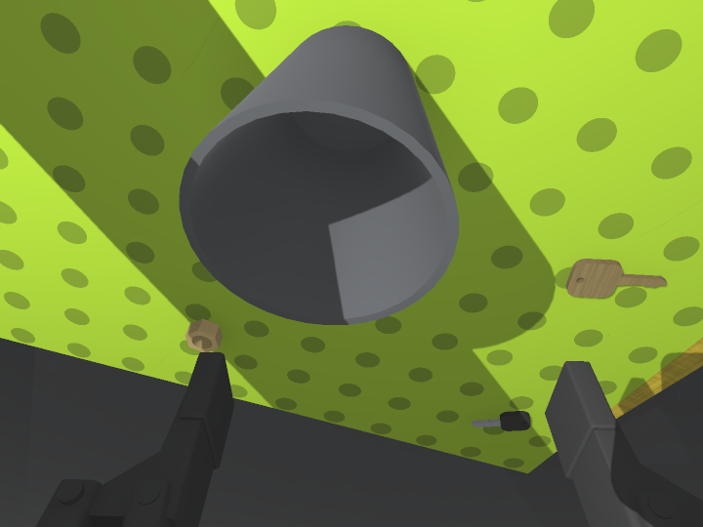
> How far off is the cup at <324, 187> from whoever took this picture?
21.3 centimeters
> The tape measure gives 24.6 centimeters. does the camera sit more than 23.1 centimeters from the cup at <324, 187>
Yes
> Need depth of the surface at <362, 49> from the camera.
19.6 centimeters
